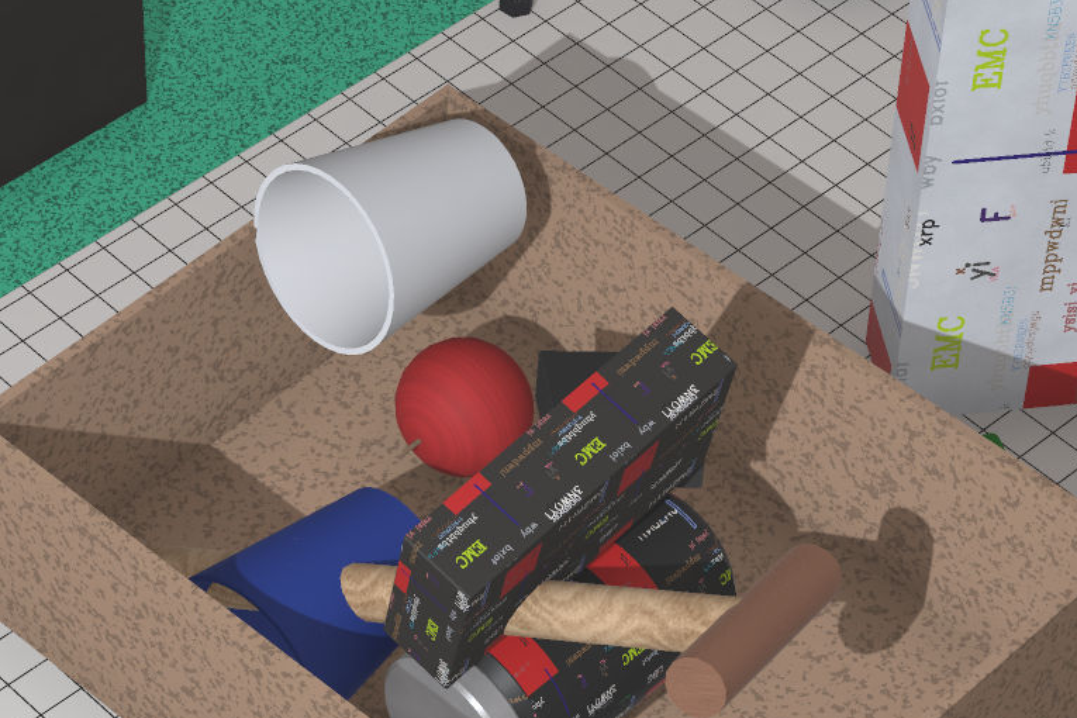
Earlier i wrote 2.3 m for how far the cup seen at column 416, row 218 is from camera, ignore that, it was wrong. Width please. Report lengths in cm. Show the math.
Depth: about 186.5 cm
Opposite edges: (337, 151), (444, 294)
Apparent span = sqrt((444 - 337)^2 + (294 - 151)^2) = 179 px
Focal length: about 4250 px
Actual span = depth * apparent span / focal length = 186.5 * 179 / 4250 = 7.9 cm
